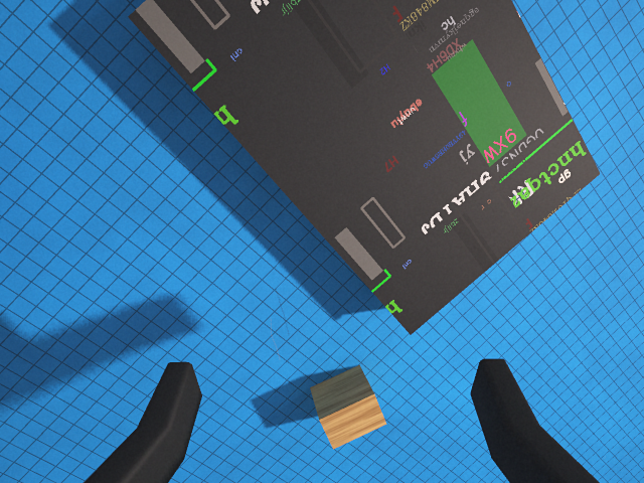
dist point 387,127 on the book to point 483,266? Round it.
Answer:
8 centimeters
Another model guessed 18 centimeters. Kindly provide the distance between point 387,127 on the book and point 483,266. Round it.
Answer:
Somewhere around 8 centimeters.
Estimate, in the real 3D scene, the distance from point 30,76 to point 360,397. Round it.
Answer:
Straight line: 20 centimeters.
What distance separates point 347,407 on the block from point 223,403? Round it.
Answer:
Looks like 7 centimeters.
